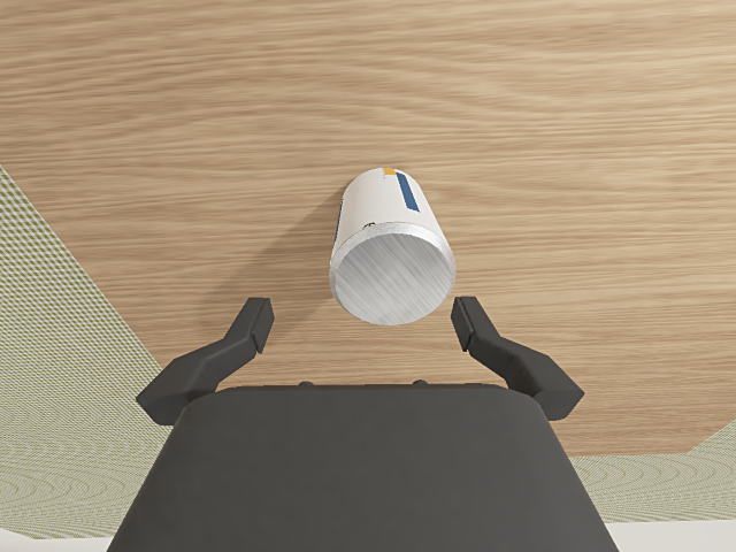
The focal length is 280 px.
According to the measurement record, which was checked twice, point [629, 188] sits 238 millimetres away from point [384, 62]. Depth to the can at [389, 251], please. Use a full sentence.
The range from the camera to the can at [389, 251] is 151 millimetres.

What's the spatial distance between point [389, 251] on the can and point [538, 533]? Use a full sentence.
In the real scene, point [389, 251] on the can and point [538, 533] are separated by 118 millimetres, point to point.

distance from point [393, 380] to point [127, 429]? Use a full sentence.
In the real scene, point [393, 380] and point [127, 429] are separated by 2531 millimetres, point to point.

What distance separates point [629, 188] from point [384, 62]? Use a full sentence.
The distance from point [629, 188] to point [384, 62] is 238 millimetres.

